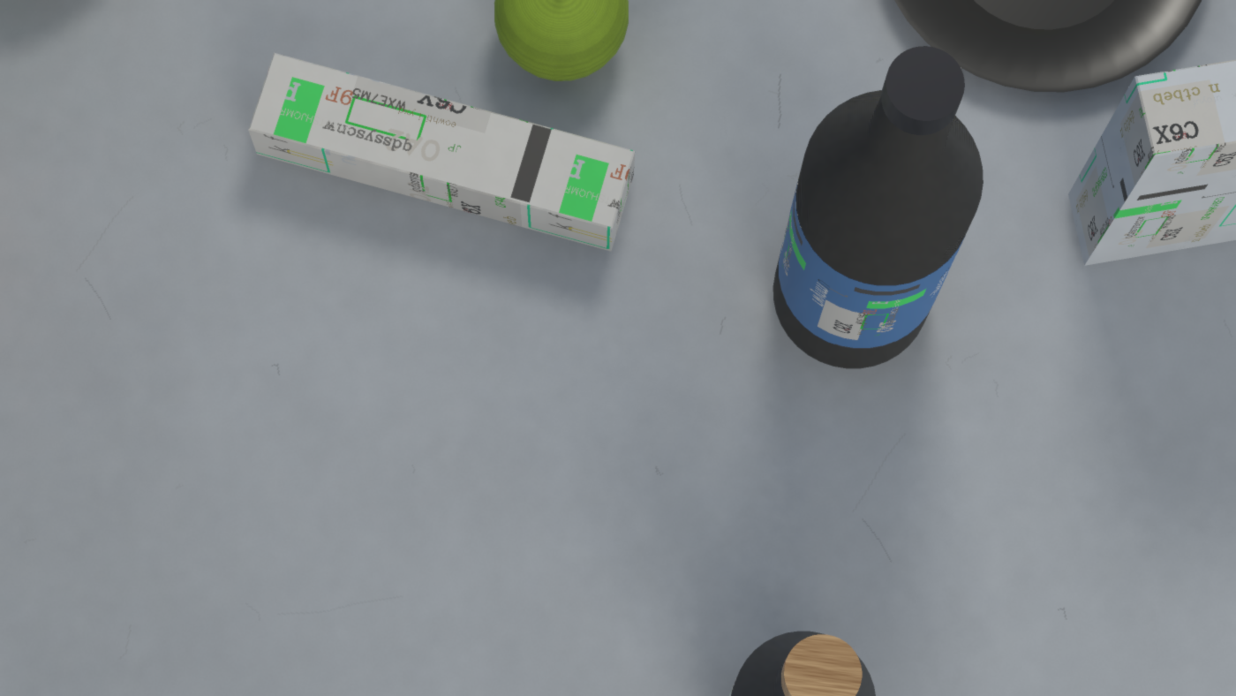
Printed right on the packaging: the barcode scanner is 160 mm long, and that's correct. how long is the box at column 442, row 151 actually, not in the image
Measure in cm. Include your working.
Depth ≈ 132.6 cm
Edge pixels: (257, 101), (625, 201)
Span in the image = √((625 − 257)² + (201 − 101)²) = 381 px
Focal length ≈ 2800 px
Physical span = depth × span in the image ÷ focal length = 132.6 × 381 ÷ 2800 = 18.0 cm
